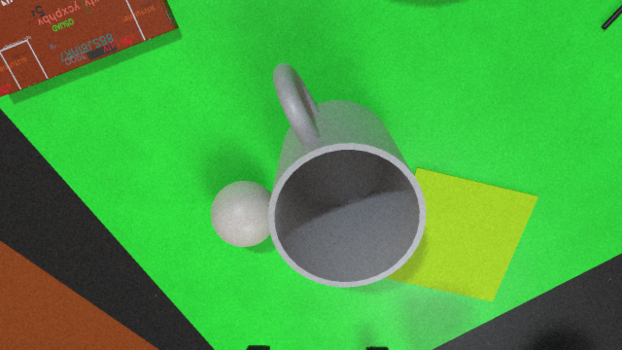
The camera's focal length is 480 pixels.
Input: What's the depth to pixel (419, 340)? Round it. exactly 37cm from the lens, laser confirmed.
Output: 37cm
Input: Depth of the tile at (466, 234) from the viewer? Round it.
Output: 34cm
